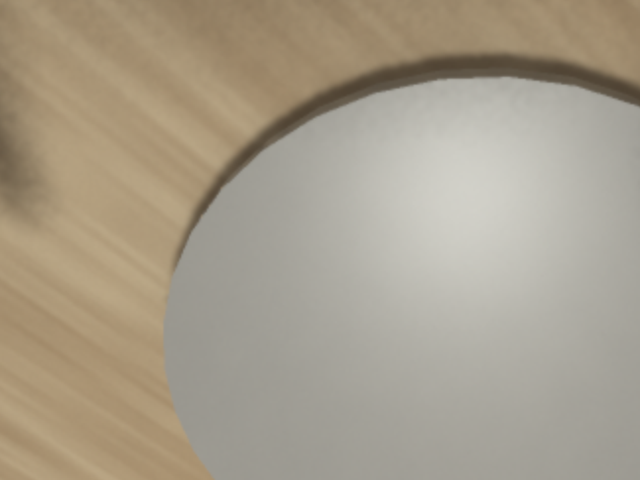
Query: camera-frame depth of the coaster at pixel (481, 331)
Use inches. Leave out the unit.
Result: 4.8
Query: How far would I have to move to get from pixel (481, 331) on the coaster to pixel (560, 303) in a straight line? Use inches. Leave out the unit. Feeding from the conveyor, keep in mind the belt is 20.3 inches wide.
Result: 0.5
